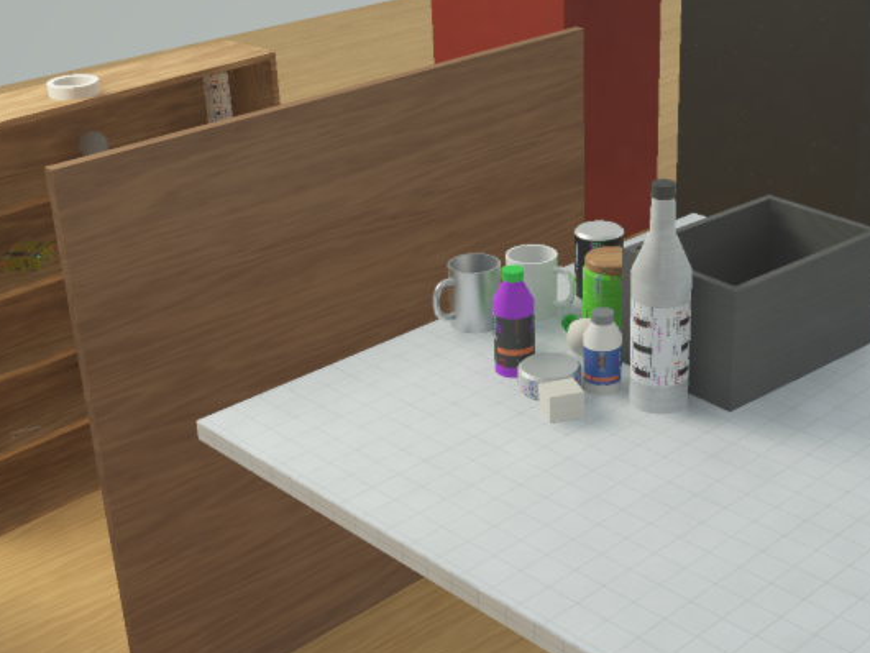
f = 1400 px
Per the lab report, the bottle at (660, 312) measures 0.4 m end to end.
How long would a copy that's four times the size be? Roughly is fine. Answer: 1.6 m
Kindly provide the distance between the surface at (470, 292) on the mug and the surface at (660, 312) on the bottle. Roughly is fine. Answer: About 0.5 m
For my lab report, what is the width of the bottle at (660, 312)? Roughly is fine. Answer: About 0.1 m
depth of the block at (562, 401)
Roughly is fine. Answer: About 2.3 m
